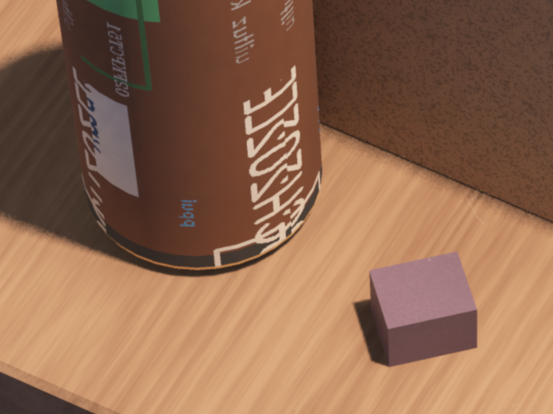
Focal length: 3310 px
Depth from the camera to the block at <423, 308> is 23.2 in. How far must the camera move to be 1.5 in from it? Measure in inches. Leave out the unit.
21.7

